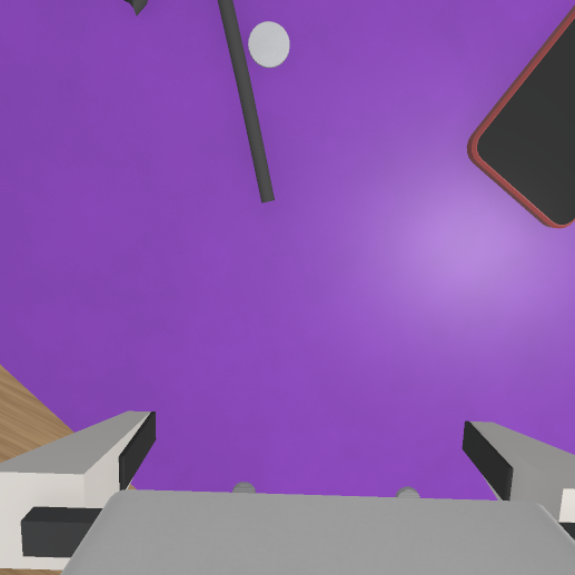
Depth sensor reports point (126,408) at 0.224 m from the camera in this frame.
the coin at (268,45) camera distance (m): 0.19
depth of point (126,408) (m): 0.224
